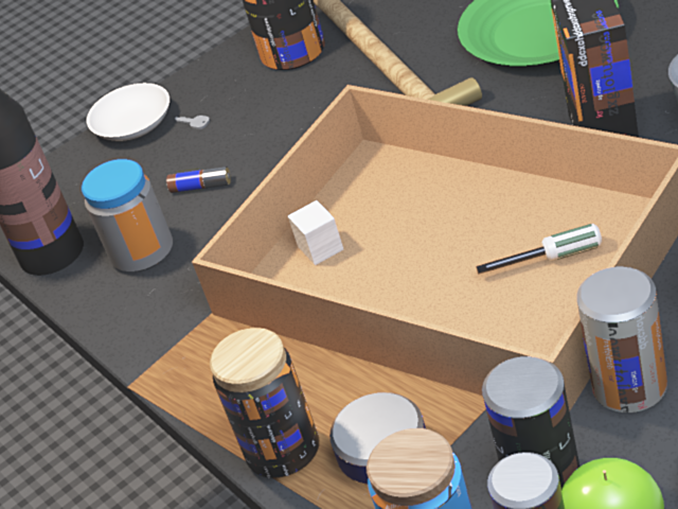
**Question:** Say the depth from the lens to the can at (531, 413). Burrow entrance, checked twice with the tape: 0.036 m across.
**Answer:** approx. 1.177 m

